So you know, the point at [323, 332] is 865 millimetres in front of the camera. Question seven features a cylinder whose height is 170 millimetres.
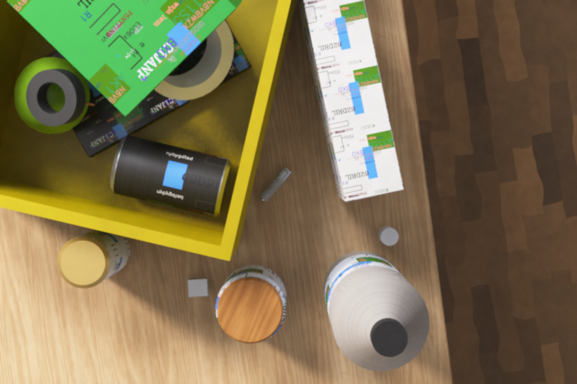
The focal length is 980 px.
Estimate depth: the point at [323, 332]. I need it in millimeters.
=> 865 millimetres
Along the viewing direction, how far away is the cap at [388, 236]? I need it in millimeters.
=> around 838 millimetres
